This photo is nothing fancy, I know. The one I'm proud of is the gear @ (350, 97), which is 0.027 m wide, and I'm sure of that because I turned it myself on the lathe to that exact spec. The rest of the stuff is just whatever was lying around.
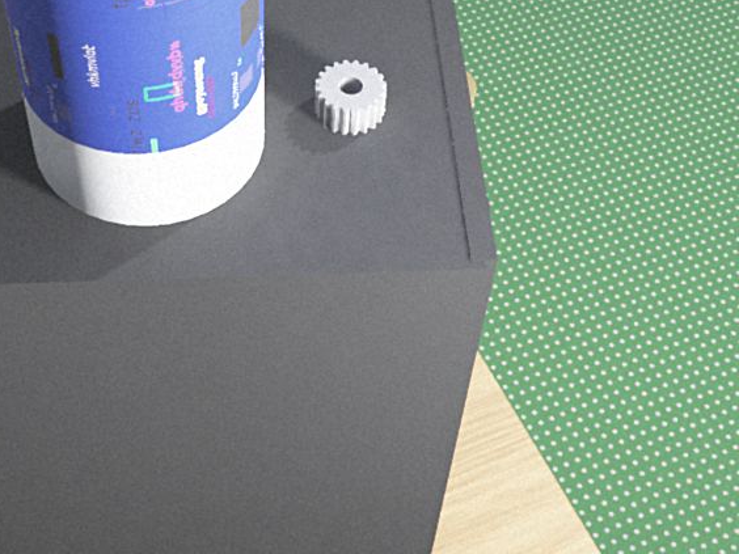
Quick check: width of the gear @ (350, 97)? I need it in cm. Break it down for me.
Physical span ≈ 2.7 cm (given)
There's nothing to calculate: the width is 2.7 cm.
